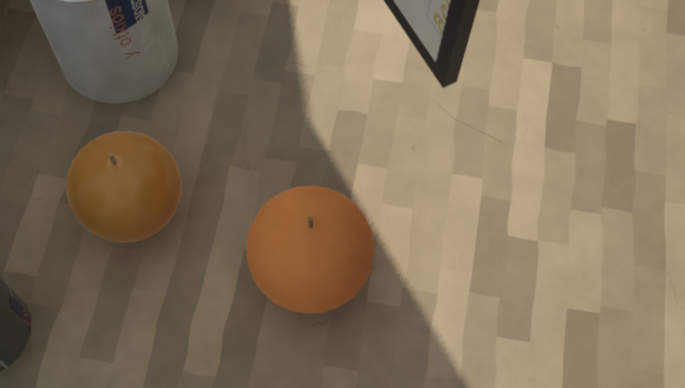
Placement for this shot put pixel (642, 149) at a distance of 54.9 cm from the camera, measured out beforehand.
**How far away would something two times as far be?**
That would be 109.8 cm.

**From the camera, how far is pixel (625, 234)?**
Depth: 52.4 cm.

